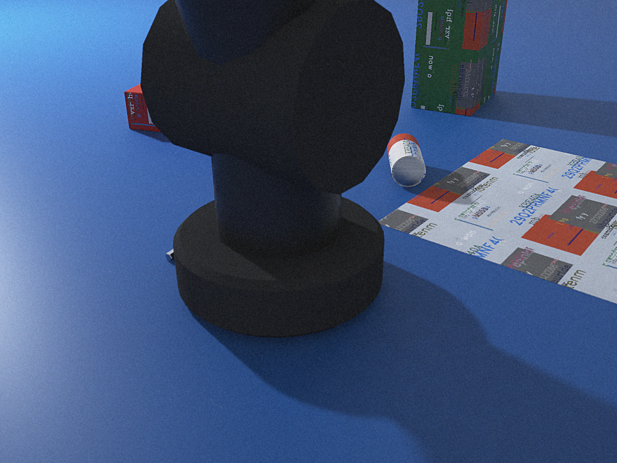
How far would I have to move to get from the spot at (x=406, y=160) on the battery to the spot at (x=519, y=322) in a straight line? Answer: The direct distance between the spot at (x=406, y=160) on the battery and the spot at (x=519, y=322) works out to 181 millimeters.
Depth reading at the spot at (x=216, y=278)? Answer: The camera sees the spot at (x=216, y=278) at a depth of 330 millimeters.
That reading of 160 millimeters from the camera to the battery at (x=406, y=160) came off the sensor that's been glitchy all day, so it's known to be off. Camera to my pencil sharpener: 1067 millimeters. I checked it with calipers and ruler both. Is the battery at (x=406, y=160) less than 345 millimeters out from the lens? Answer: No.
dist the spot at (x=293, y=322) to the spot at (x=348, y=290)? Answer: The Euclidean distance from the spot at (x=293, y=322) to the spot at (x=348, y=290) measures 33 millimeters.
